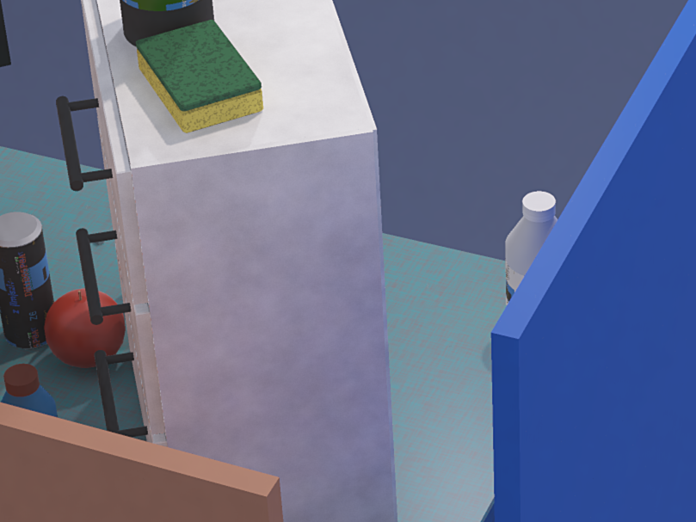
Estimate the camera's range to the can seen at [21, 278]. ~2.35 meters
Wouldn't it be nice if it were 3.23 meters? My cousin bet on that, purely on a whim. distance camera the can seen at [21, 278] ~2.35 meters
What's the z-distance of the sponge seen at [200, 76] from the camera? ~1.94 meters
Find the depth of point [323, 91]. ~1.96 meters
